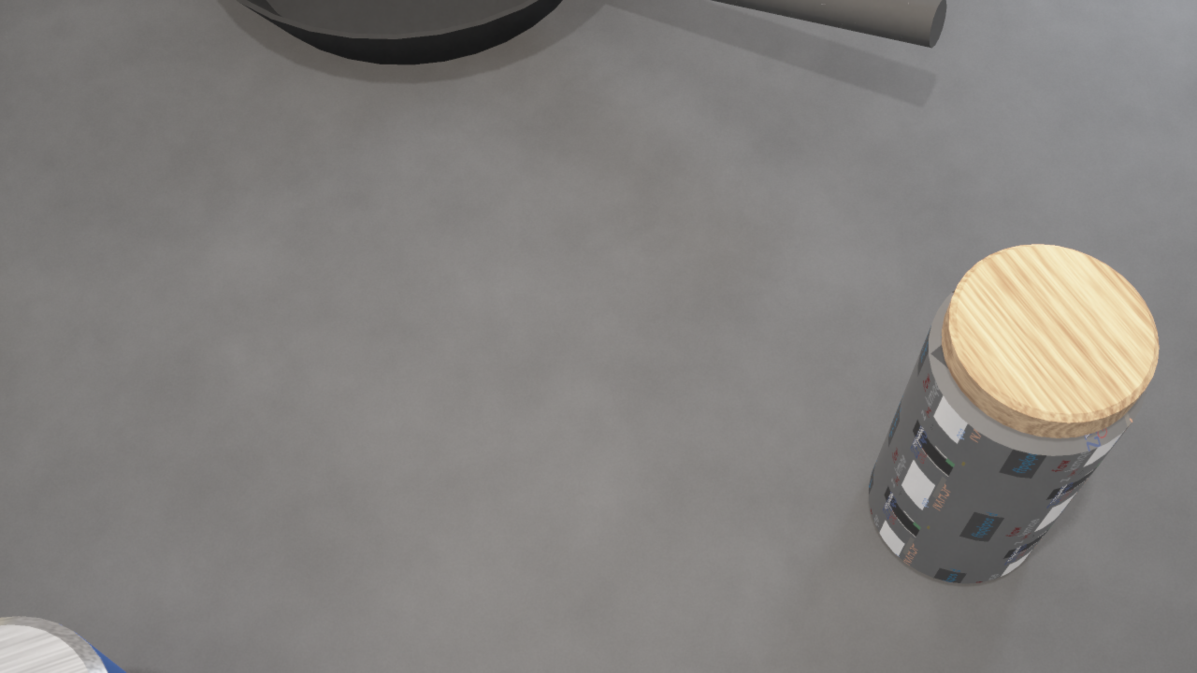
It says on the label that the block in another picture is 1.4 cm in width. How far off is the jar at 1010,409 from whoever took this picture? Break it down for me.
Real span ≈ 6.9 cm
Edges: (922, 348), (1088, 477)
Apparent span = √((1088 - 922)² + (477 - 348)²) = 210 px
Focal length ≈ 1290 px
Distance from the camera = focal length · real span / apparent span = 1290 · 6.9 / 210 = 42.4 cm
